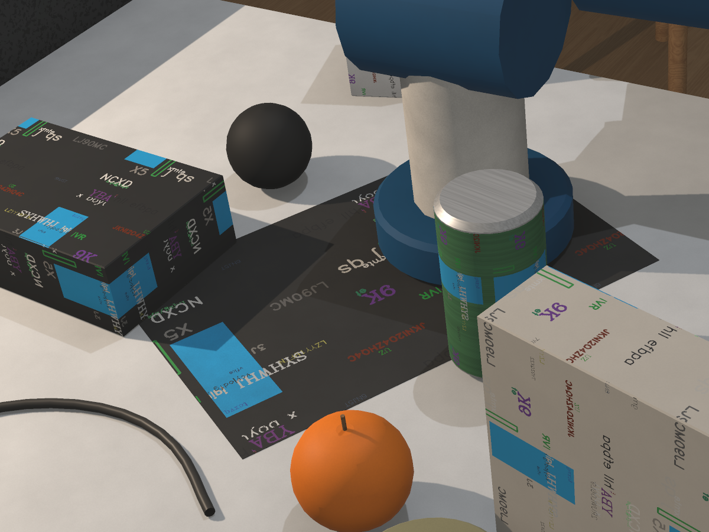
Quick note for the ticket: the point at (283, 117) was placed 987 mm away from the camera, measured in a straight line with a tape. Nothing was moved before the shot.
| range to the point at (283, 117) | 987 mm |
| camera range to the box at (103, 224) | 907 mm |
